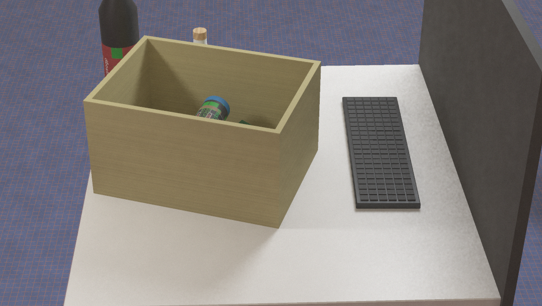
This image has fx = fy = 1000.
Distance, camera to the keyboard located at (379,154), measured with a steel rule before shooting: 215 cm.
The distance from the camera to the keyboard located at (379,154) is 215 cm.
